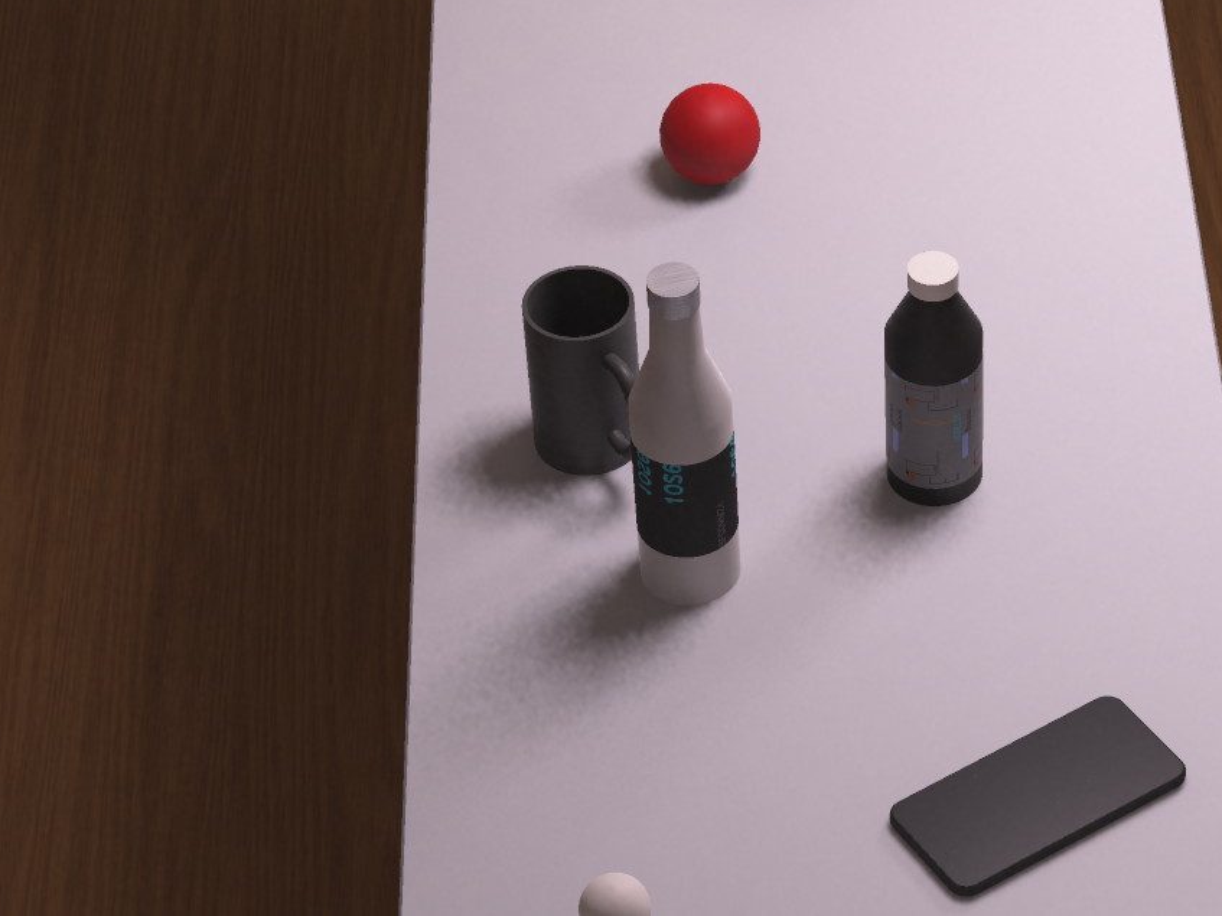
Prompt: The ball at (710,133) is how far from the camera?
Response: 2.85m

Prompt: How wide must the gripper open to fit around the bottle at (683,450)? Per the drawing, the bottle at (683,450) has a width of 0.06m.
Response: 0.06m

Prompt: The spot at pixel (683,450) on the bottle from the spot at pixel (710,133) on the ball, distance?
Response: 0.39m

